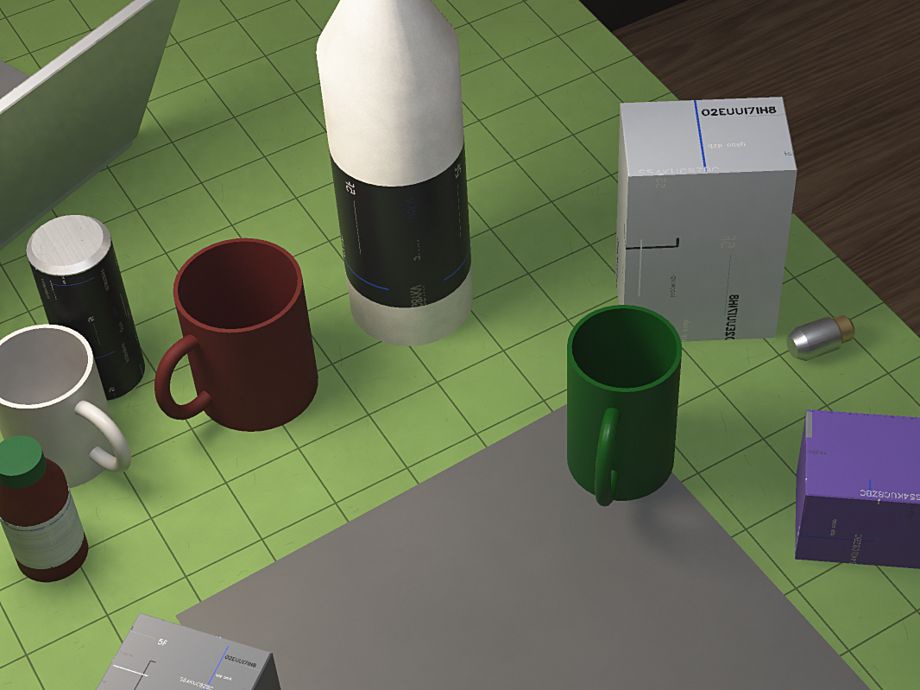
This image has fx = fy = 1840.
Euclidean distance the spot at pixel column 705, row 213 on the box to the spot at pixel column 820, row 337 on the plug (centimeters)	13.5
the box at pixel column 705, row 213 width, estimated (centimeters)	11.3
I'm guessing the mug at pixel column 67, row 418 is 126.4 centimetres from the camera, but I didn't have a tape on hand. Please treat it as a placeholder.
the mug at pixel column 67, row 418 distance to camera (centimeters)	115.7
